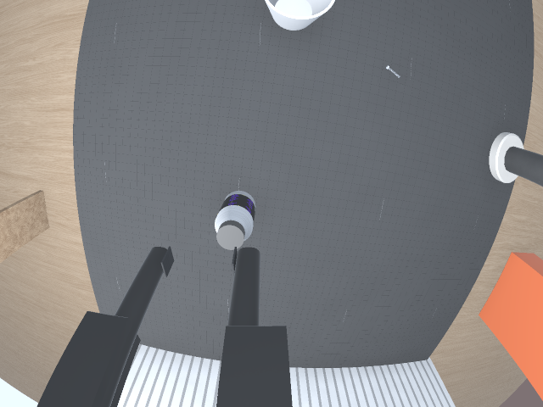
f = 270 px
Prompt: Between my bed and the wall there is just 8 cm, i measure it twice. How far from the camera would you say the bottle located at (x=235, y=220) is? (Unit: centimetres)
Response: ~28.9 cm

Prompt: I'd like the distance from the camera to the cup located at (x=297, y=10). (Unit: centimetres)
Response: ~27.8 cm

